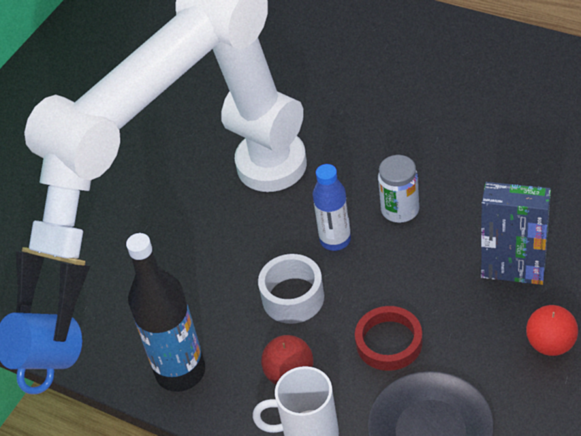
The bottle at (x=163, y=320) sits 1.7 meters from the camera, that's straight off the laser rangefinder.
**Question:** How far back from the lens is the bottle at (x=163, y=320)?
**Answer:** 1.7 meters

